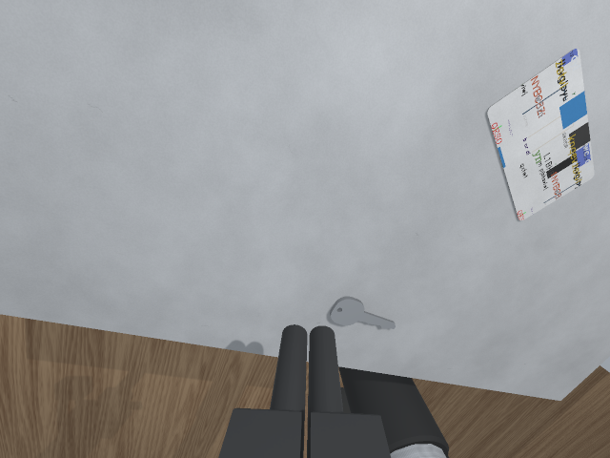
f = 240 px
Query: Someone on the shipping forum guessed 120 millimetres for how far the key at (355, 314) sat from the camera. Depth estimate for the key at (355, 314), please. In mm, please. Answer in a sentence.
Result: Measured from the camera, the key at (355, 314) is 181 millimetres away.
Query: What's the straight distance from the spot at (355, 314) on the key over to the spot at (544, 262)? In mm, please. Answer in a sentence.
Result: The vector from the spot at (355, 314) on the key to the spot at (544, 262) has a length of 154 millimetres.
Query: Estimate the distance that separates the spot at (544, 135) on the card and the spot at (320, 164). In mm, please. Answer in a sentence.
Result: Taking depth into account, the spot at (544, 135) on the card and the spot at (320, 164) are 138 millimetres apart.
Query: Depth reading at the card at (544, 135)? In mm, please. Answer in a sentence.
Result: The camera sees the card at (544, 135) at a depth of 146 millimetres.
